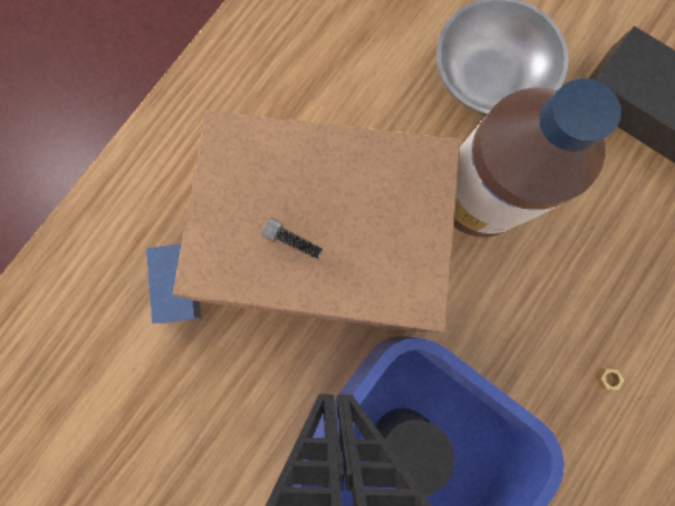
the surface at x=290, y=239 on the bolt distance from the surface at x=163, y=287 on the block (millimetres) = 111
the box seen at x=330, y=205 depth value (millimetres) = 280
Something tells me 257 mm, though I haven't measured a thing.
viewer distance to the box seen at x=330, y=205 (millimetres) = 280
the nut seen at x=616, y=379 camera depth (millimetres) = 349
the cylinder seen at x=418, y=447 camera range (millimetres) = 293
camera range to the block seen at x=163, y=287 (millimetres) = 322
